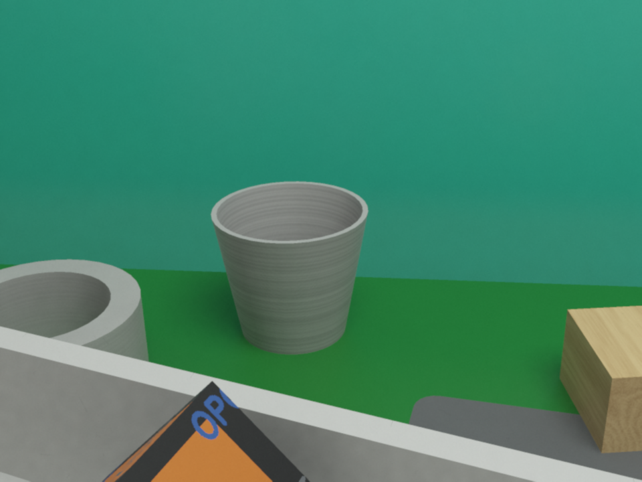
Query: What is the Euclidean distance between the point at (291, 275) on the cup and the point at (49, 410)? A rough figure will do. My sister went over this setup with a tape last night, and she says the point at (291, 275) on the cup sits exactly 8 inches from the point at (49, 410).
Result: 8 inches
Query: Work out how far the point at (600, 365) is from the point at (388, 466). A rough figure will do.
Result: 8 inches
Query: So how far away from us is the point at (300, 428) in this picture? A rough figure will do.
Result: 18 inches
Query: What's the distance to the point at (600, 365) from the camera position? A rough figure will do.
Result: 23 inches
